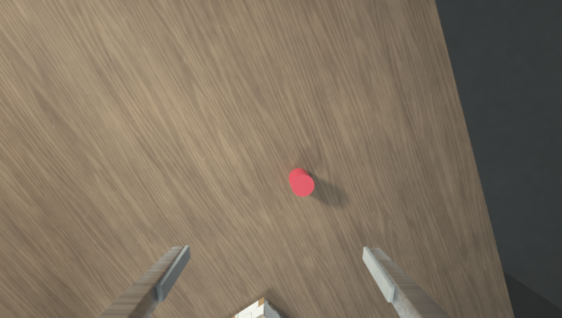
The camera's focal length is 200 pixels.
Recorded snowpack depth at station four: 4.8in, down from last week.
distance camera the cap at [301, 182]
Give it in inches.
It's 8.6in away.
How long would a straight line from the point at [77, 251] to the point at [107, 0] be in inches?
Around 11.2in, point to point.
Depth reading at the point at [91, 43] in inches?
Close to 8in.
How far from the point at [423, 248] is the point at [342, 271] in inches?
Approximately 4.6in.
